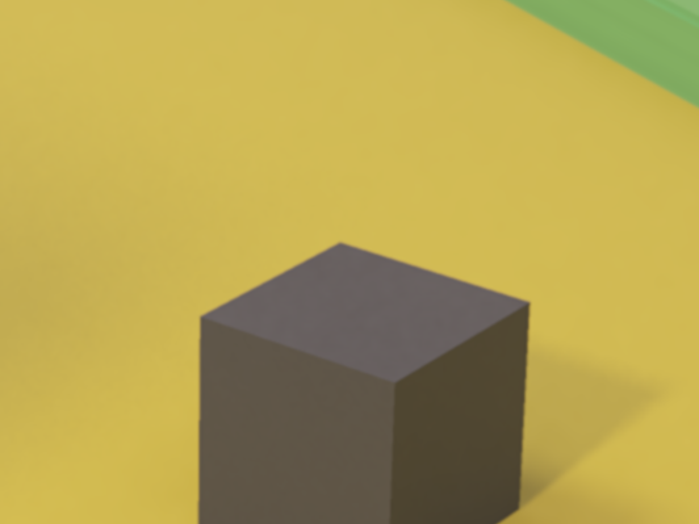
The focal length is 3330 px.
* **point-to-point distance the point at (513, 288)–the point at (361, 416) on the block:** 7.5 centimetres
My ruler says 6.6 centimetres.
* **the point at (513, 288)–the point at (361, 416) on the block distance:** 6.6 centimetres
